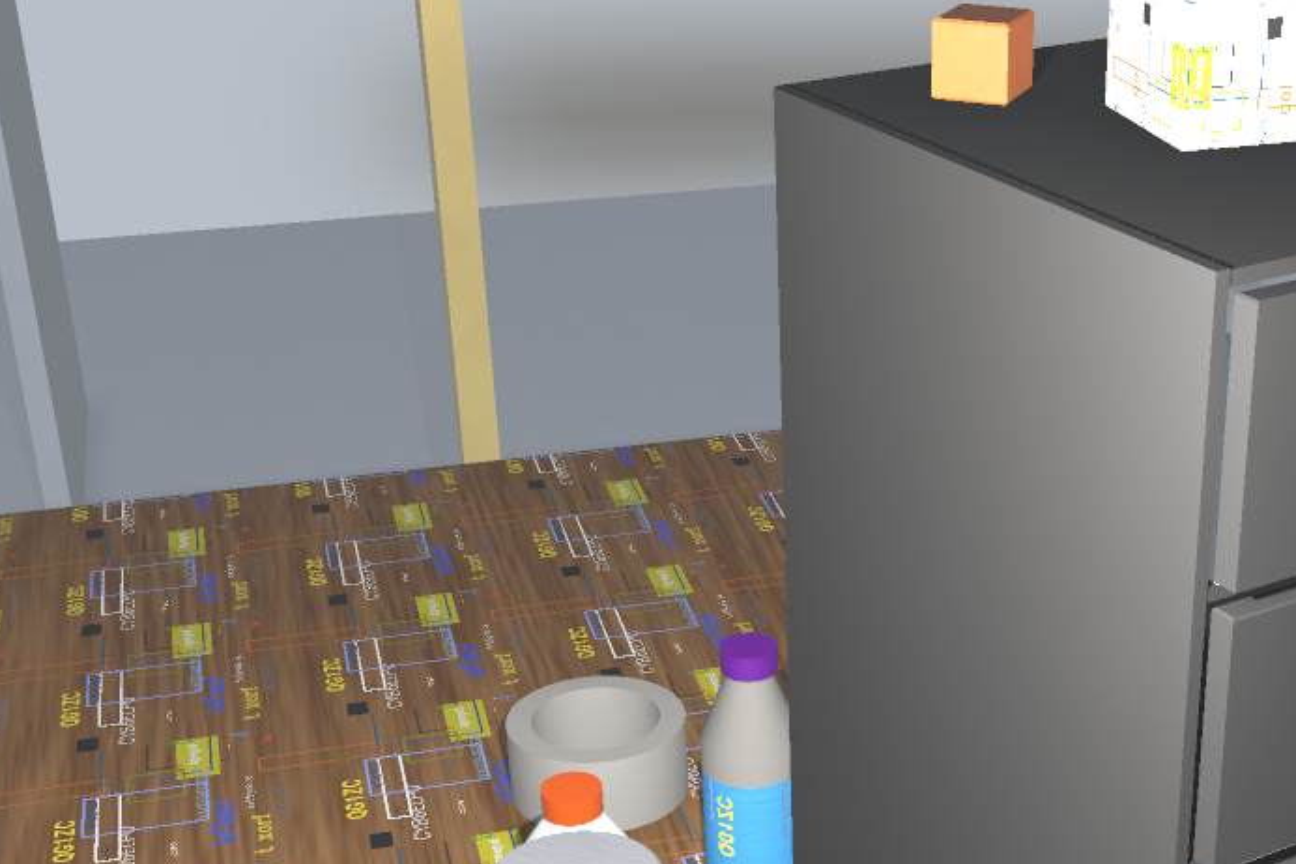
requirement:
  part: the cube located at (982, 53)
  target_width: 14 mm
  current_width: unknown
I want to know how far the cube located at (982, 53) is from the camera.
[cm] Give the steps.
Real size ~ 4.1 cm
Edges: (932, 54), (1031, 54)
Size in pixels = 1031 - 932 = 99 px
Focal length ~ 2260 px
Depth = focal length * real size / size in pixels = 2260 * 4.1 / 99 = 93.6 cm
